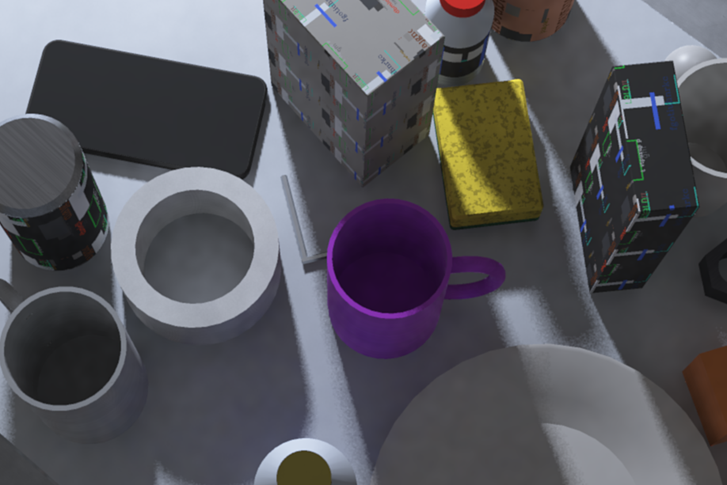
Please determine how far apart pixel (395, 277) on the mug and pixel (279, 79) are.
about 15.3 cm

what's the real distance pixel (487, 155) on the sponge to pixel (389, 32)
about 15.3 cm

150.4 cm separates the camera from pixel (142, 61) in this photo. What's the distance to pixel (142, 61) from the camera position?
150.4 cm

